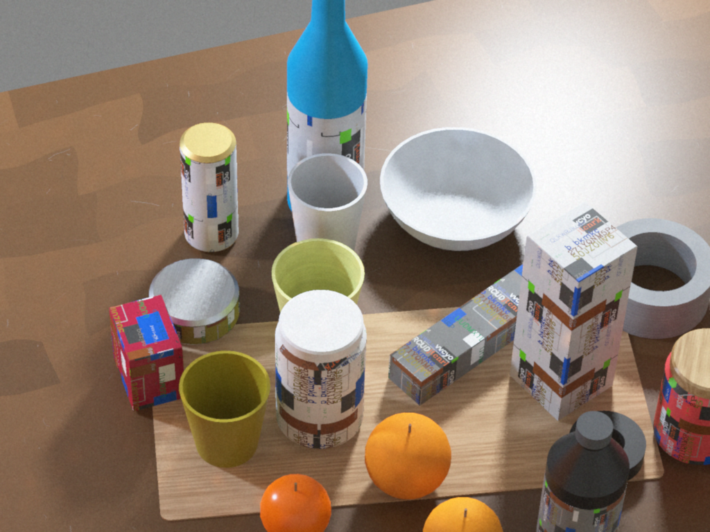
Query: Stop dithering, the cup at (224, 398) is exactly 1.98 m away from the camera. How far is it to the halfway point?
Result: It works out to 0.99 m.
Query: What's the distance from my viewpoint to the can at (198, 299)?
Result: It's 2.05 m away.
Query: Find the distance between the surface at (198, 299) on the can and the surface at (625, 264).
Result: It comes to 0.41 m.
